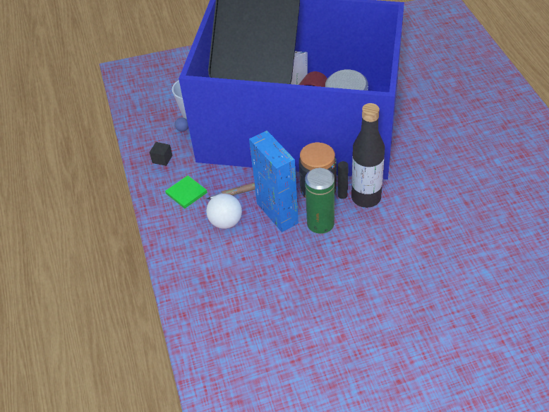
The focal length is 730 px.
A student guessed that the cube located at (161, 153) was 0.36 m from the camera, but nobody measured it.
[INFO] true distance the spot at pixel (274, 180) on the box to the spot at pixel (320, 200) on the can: 0.09 m
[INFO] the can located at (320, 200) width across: 0.05 m
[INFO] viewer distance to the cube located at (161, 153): 1.5 m
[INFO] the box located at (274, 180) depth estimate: 1.31 m
